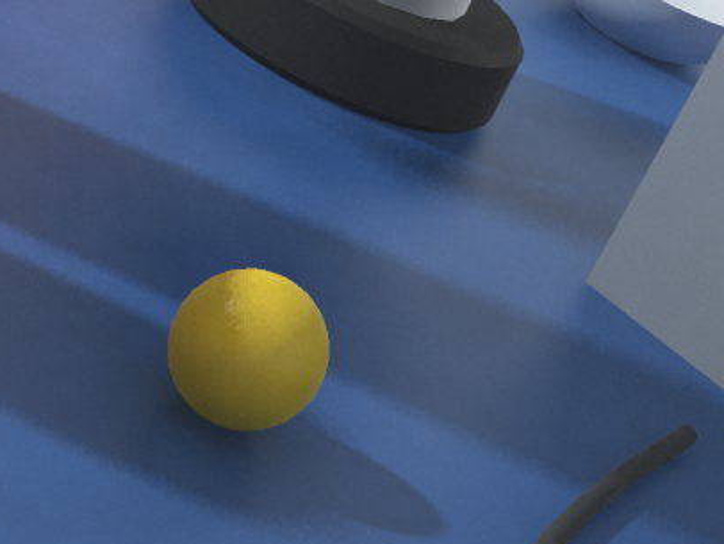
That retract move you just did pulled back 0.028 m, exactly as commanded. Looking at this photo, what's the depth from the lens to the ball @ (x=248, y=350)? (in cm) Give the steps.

Actual size ≈ 4.2 cm
Edges: (168, 349), (329, 349)
Size in the image = 329 − 168 = 161 px
Focal length ≈ 2730 px
Depth = focal length × actual size / size in the image = 2730 × 4.2 / 161 = 71.2 cm
